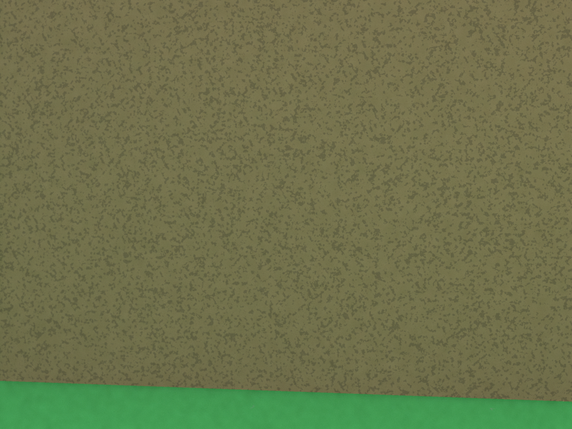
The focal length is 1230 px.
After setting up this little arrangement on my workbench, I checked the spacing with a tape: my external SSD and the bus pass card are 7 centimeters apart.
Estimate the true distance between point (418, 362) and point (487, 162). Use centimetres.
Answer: 5.6 cm
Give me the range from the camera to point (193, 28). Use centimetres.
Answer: 32.6 cm
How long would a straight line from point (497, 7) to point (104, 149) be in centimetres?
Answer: 11.1 cm
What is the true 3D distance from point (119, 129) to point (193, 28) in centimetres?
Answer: 3.4 cm
